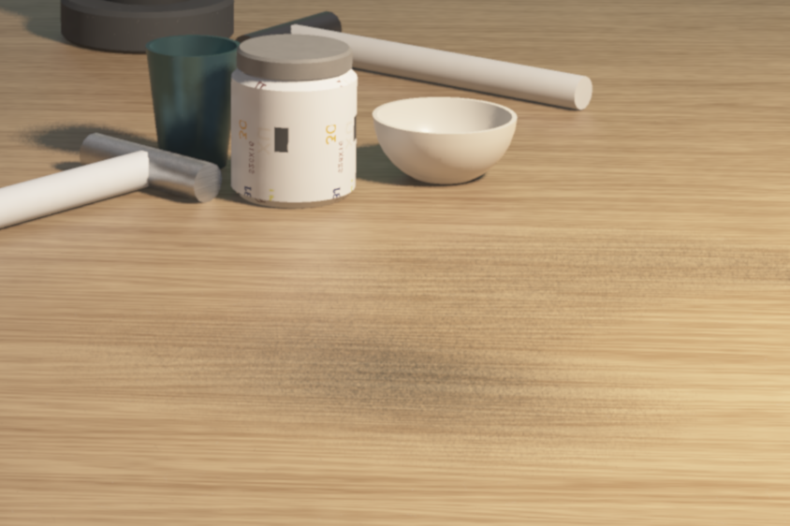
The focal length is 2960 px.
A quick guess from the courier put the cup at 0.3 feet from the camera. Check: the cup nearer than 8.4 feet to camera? Yes.
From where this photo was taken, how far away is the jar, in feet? 6.4 feet.
